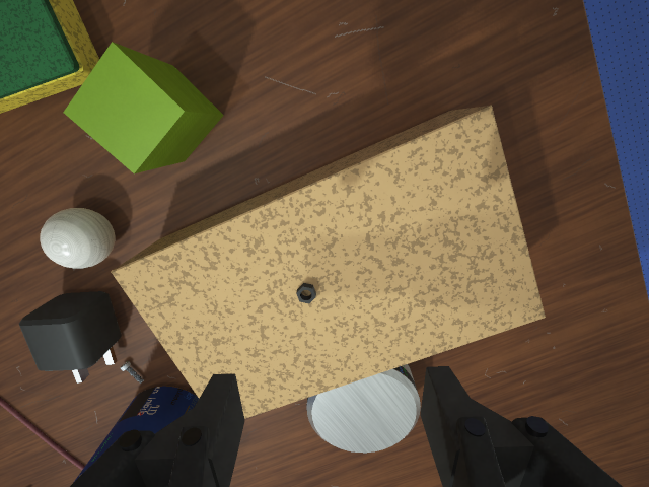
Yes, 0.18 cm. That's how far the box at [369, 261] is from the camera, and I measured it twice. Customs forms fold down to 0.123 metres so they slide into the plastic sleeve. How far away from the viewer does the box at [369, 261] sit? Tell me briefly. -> About 0.183 metres, going by the photo. Is 0.18 cm a typo?
